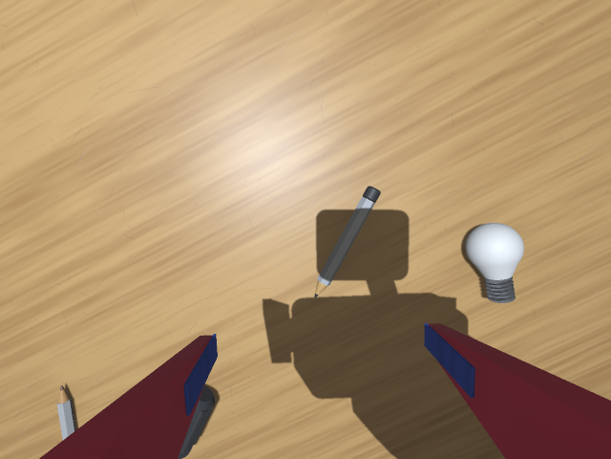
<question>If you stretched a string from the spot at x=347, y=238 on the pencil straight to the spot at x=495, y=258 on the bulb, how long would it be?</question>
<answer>0.095 metres</answer>
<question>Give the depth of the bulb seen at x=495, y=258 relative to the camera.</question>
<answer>0.182 metres</answer>
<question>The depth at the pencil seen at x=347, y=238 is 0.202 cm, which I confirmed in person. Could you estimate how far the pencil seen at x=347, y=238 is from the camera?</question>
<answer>That 0.202 cm doesn't fit this picture. I'd estimate 0.202 metres.</answer>
